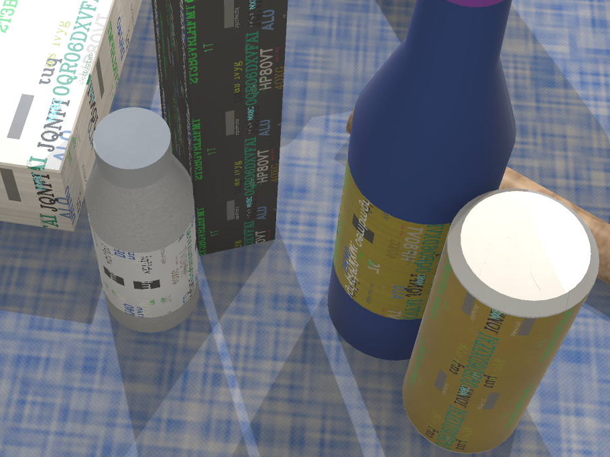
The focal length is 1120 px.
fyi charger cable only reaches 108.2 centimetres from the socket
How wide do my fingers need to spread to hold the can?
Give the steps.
Distance from the camera: about 41.3 cm
Edge pixels: (431, 287), (555, 354)
Span in pixels = sqrt((555 - 431)^2 + (354 - 287)^2) = 141 px
Physical span = distance from the camera * span in pixels / focal length = 41.3 * 141 / 1120 = 5.2 cm
